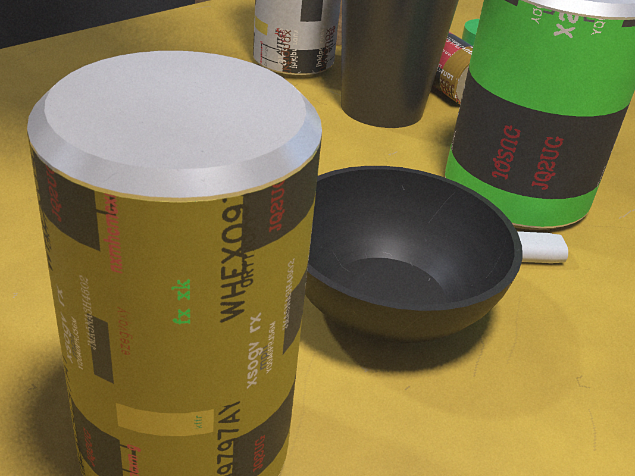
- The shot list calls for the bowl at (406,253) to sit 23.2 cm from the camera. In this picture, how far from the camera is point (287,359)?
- 19.7 cm
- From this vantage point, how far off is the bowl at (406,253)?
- 32.4 cm
